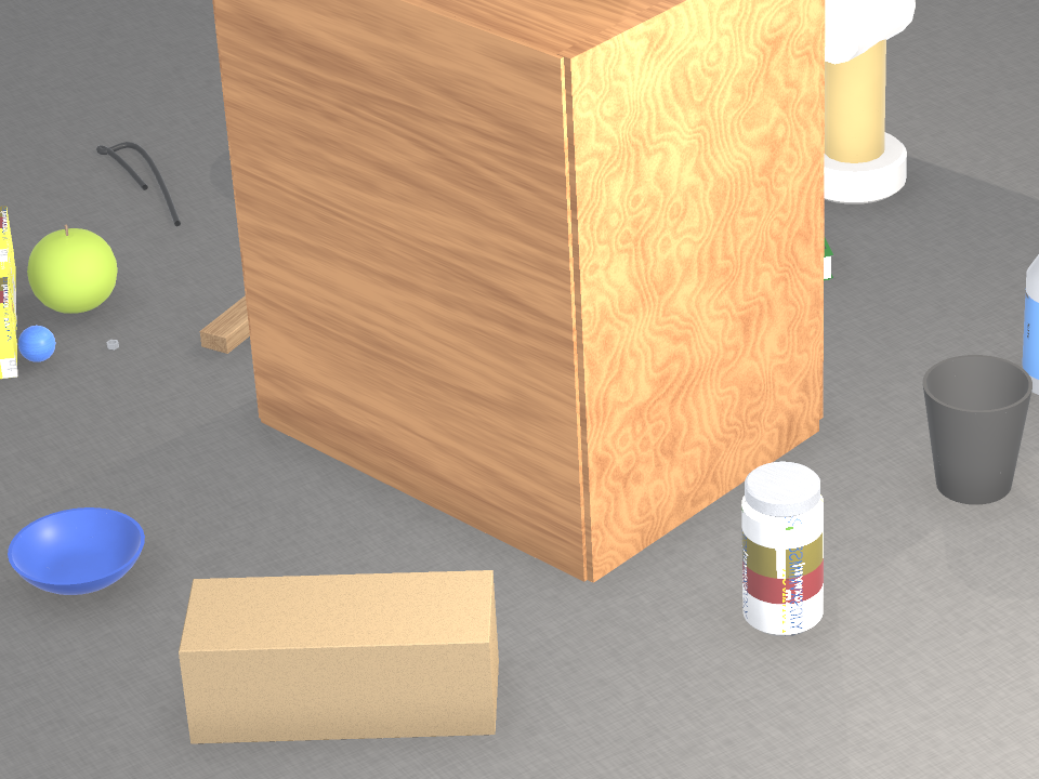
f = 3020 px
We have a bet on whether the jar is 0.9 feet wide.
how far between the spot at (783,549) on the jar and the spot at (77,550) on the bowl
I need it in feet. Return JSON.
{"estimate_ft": 1.9}

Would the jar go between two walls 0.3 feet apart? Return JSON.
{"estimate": true}

